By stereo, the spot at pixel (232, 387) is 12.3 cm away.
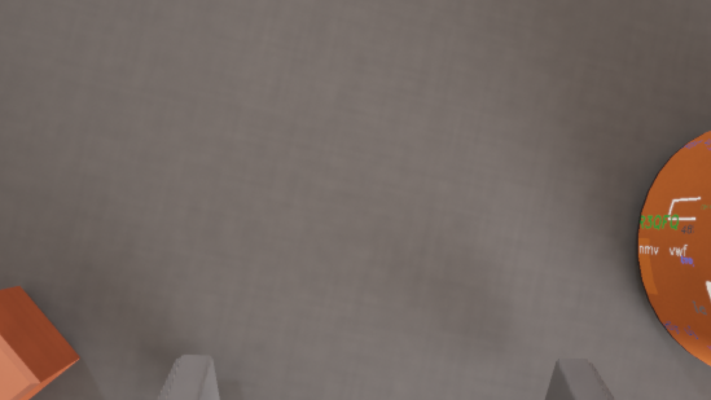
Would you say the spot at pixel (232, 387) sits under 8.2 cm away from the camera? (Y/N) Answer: N
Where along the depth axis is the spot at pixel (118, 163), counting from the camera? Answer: 12.2 cm
